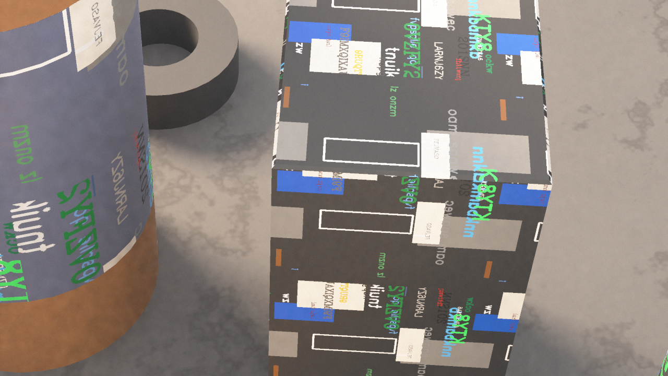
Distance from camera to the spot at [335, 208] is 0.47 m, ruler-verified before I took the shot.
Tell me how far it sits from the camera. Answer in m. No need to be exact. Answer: 0.47 m.
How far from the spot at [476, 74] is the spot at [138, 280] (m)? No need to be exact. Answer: Approximately 0.25 m.
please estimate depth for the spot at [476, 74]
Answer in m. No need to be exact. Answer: Approximately 0.49 m.
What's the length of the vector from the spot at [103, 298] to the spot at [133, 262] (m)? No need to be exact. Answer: Approximately 0.02 m.
